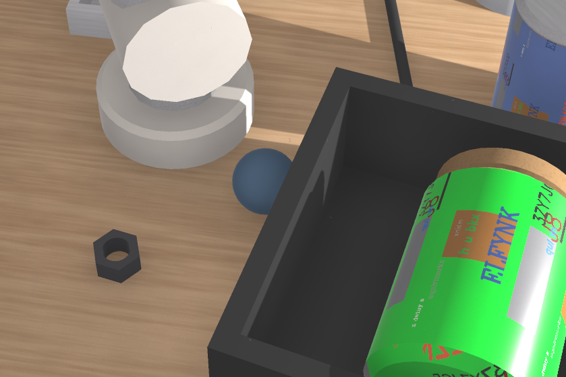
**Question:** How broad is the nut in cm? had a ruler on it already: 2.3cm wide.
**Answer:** 2.3cm

